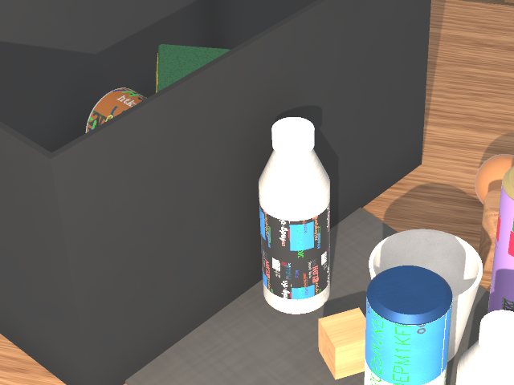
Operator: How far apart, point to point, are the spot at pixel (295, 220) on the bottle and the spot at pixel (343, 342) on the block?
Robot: Roughly 9.3 centimetres.
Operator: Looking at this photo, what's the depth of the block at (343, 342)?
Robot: The depth is 86.3 centimetres.
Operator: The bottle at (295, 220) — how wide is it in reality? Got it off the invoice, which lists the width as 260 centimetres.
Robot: About 5 centimetres, going by the photo. Is 260 centimetres a typo?
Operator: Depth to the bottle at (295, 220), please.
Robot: It's 87.6 centimetres away.
